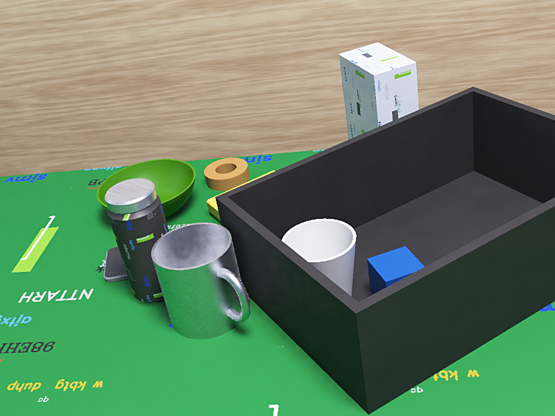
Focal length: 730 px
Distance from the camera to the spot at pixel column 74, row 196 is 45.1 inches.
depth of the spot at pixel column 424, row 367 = 27.5 inches
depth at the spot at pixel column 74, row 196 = 45.1 inches
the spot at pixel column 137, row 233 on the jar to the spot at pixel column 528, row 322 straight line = 17 inches
